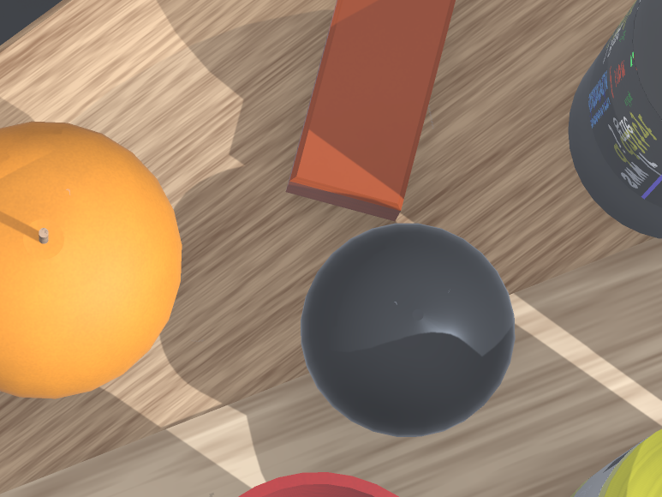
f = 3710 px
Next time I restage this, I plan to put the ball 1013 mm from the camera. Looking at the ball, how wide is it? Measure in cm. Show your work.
Distance from the camera ≈ 97.4 cm
Endpoints: (301, 330), (514, 330)
Apparent size = 514 - 301 = 213 px
True size = distance from the camera · apparent size / focal length = 97.4 · 213 / 3710 = 5.6 cm
